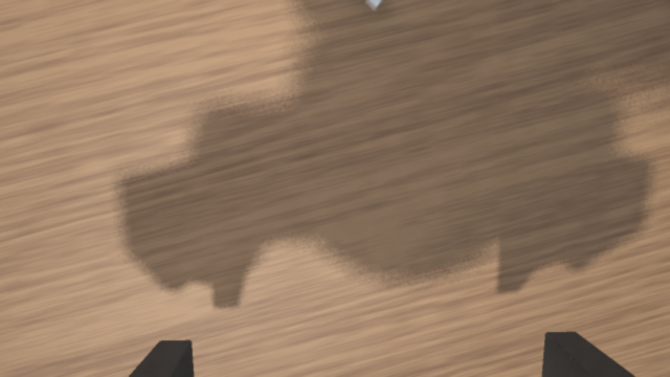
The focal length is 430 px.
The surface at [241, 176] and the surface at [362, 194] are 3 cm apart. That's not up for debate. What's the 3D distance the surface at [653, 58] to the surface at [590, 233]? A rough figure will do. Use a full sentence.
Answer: Between the surface at [653, 58] and the surface at [590, 233], the distance is 5 cm.
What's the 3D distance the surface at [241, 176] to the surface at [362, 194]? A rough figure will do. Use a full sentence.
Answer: In the real scene, the surface at [241, 176] and the surface at [362, 194] are separated by 3 cm, point to point.
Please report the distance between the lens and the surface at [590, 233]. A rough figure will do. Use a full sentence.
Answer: The camera is separated from the surface at [590, 233] by 11 cm.
